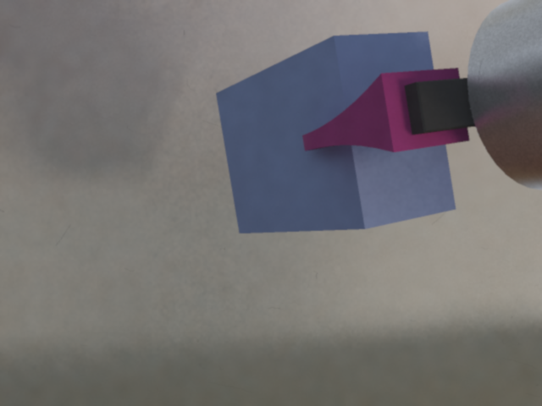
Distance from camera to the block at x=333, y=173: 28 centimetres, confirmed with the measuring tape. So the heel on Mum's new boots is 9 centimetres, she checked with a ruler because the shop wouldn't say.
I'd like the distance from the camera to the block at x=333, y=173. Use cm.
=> 28
